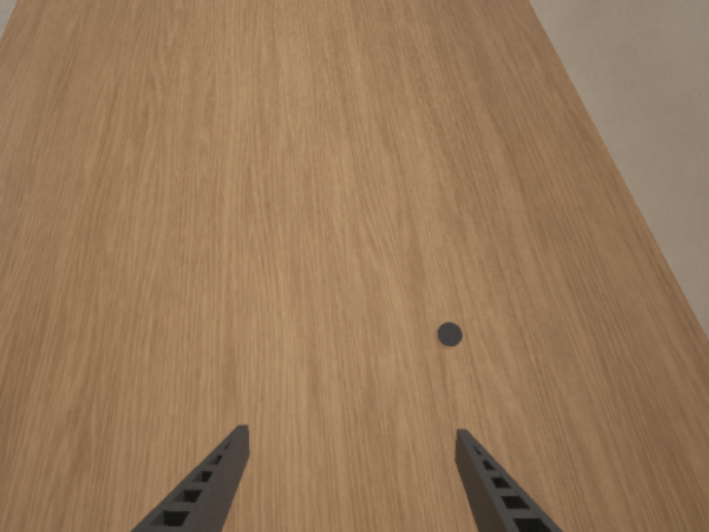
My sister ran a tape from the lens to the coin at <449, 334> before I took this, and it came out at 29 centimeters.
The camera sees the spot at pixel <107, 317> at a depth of 32 centimeters.
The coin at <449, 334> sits 29 centimeters from the camera.
